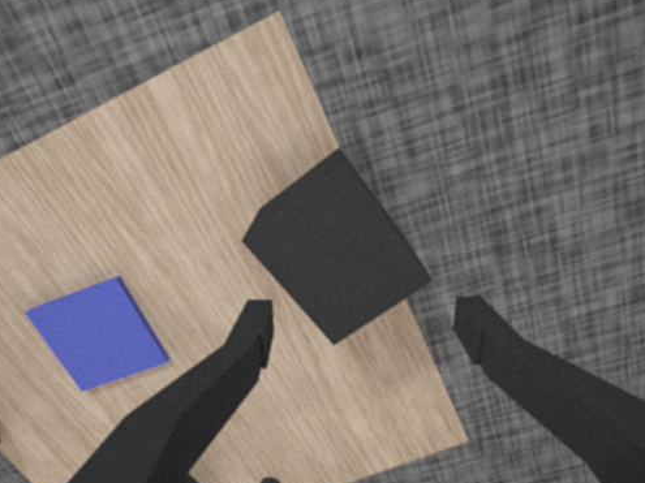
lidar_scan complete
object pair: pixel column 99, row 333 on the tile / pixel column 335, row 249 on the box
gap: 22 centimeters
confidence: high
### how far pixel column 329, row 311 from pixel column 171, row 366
17.7 centimeters.

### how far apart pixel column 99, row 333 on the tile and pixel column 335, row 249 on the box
22 centimeters.

